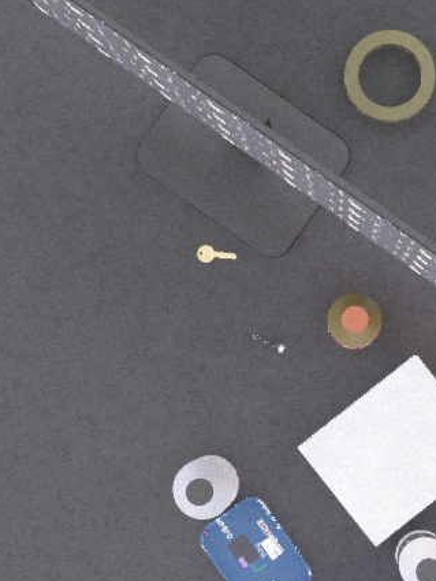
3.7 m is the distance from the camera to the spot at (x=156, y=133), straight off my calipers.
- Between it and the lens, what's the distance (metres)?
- 3.7 m
